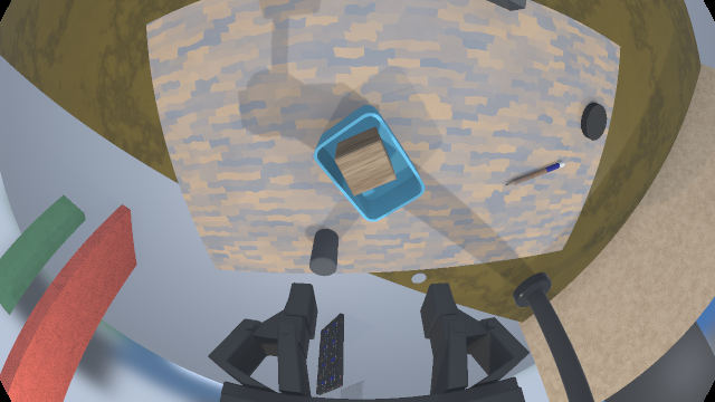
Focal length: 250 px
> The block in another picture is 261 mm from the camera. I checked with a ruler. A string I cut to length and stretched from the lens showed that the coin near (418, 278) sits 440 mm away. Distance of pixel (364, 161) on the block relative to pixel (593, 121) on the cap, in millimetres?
I get 386 mm.
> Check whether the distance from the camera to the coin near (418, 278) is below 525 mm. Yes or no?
Yes
